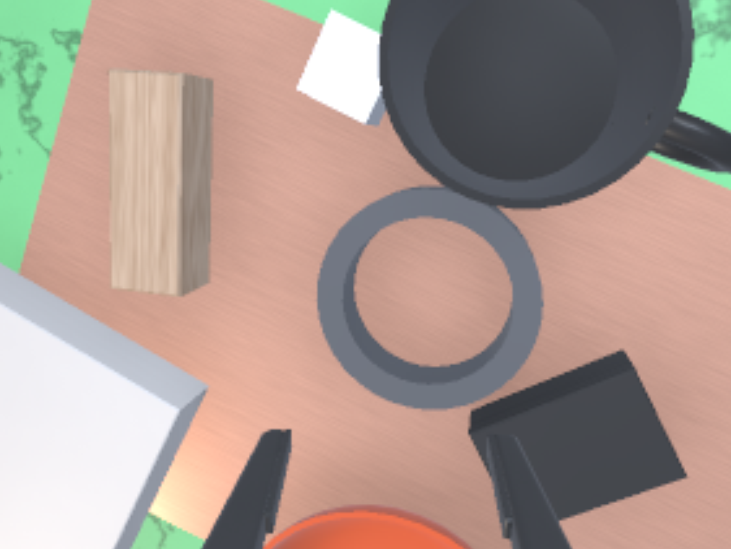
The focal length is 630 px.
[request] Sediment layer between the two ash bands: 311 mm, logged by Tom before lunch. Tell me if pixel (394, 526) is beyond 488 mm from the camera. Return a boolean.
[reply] false
